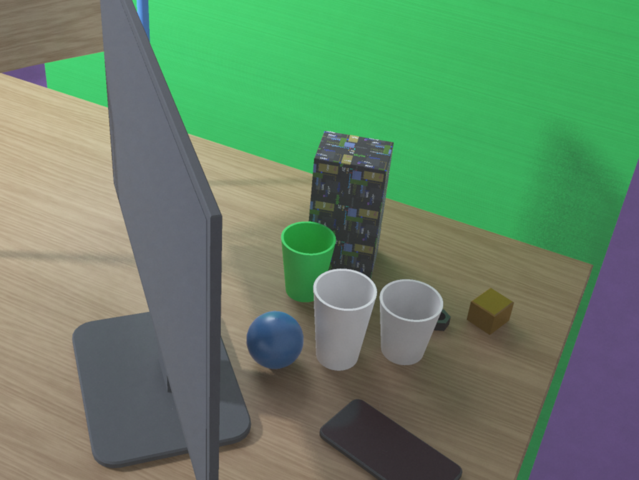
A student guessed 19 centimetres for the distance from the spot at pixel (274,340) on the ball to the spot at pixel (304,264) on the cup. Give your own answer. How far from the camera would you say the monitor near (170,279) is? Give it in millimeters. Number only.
790

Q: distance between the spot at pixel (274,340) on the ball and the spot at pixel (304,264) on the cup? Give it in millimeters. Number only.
127

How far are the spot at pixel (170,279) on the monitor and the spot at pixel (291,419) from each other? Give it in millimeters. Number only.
289

